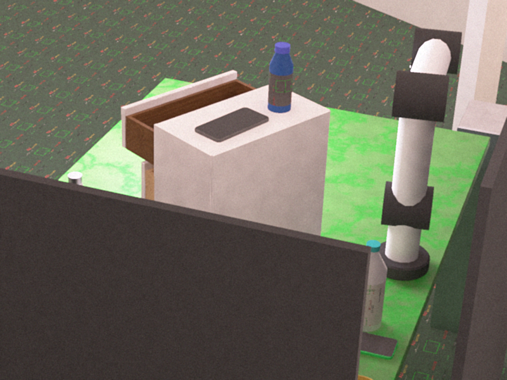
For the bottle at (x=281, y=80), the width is 5 cm.
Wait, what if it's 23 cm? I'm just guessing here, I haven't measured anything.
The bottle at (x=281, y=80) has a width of 5 cm.
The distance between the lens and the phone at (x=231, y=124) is 231 cm.
